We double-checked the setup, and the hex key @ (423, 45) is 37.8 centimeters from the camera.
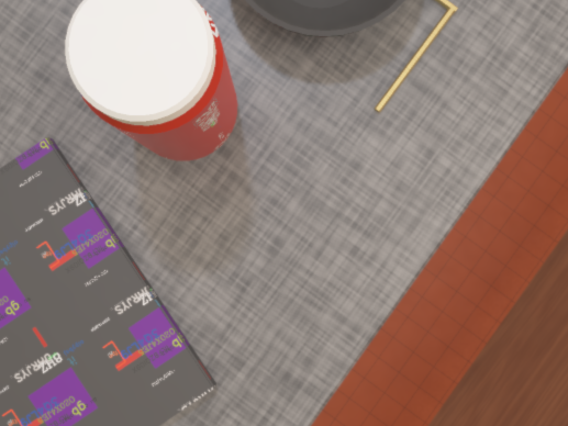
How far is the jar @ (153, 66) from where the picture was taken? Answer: roughly 24.8 centimeters
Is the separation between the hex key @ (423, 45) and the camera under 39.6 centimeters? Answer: yes
